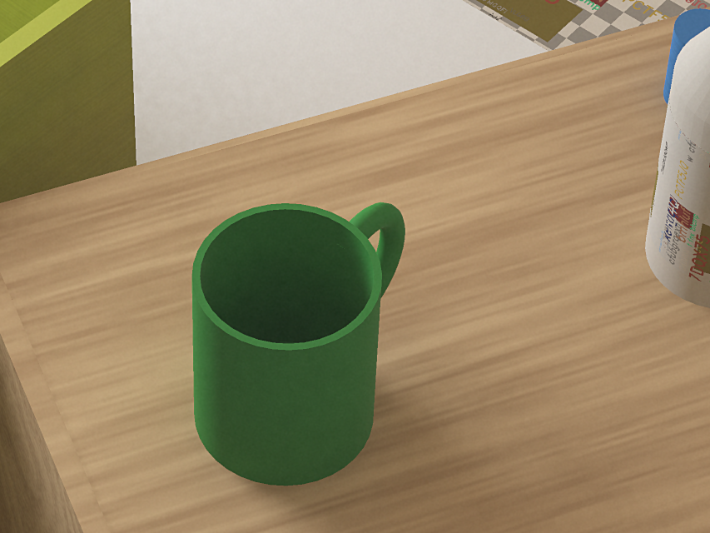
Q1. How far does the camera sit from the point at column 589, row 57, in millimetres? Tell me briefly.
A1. It's 1296 millimetres away.

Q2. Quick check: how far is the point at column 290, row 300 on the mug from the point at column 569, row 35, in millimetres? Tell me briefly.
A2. 1630 millimetres or so.

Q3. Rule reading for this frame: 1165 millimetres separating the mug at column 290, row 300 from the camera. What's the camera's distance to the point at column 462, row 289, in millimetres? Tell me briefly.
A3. That's 1211 millimetres.

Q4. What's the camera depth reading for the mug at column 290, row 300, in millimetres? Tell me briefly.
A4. That's given as 1165 millimetres.

